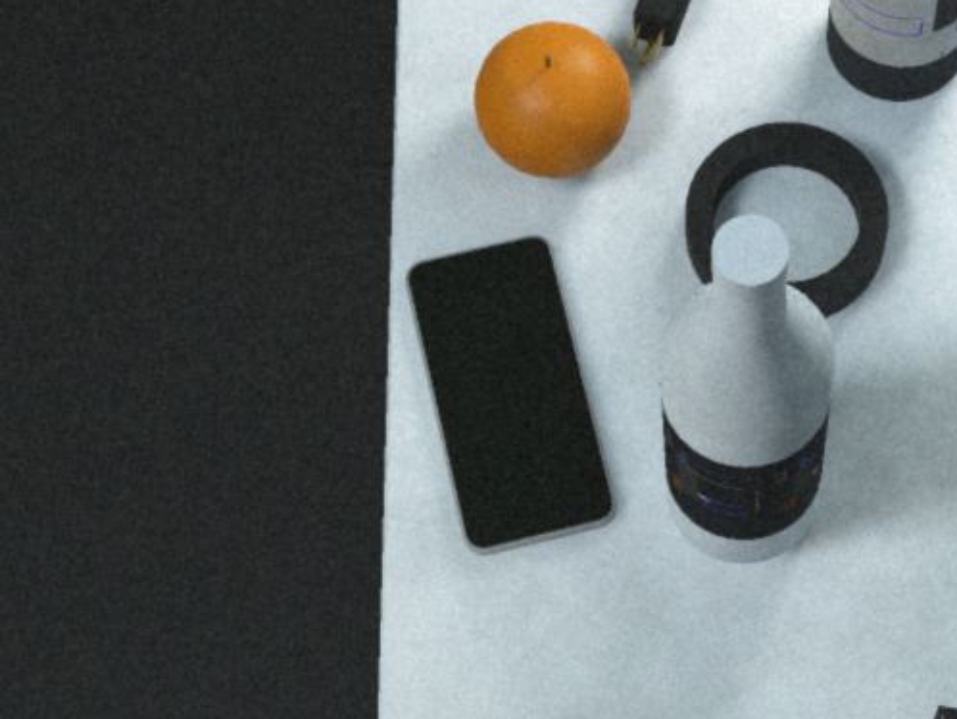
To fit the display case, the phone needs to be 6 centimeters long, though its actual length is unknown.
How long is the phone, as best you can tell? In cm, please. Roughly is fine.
16 centimeters

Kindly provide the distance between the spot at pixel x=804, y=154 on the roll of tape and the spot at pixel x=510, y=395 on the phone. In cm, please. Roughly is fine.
20 centimeters

